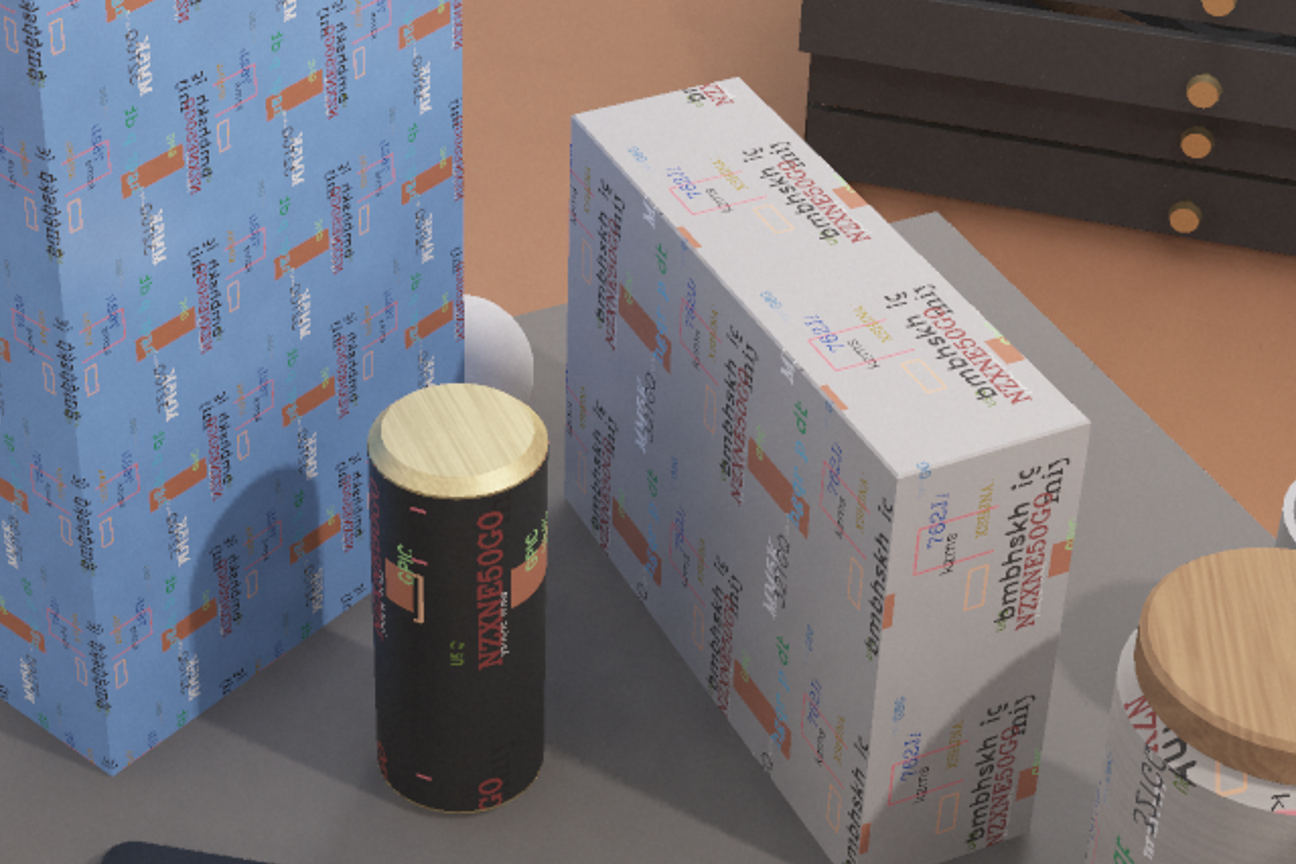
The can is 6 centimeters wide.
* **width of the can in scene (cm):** 6
